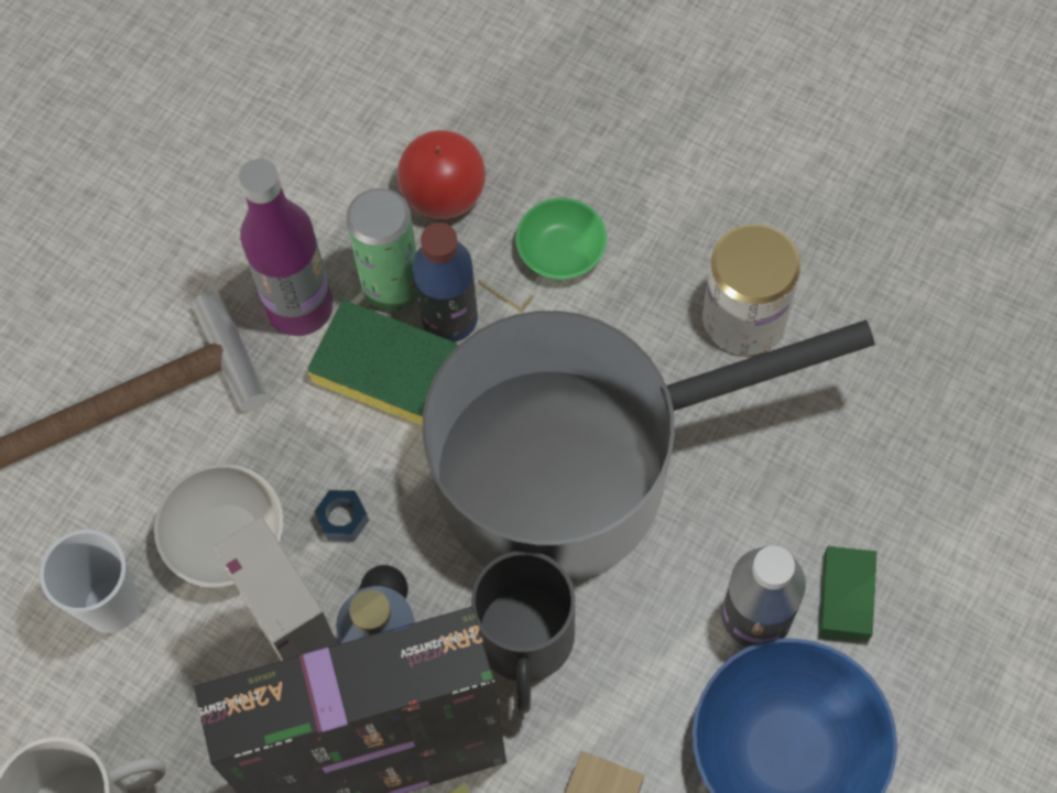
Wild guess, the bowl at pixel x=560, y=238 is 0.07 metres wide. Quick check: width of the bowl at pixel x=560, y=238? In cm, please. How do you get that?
Distance ~ 160.2 cm
Opposite edges: (516, 237), (606, 237)
Size in pixels = 606 - 516 = 90 px
Focal length ~ 1800 px
Real size = distance * size in pixels / focal length = 160.2 * 90 / 1800 = 8.0 cm
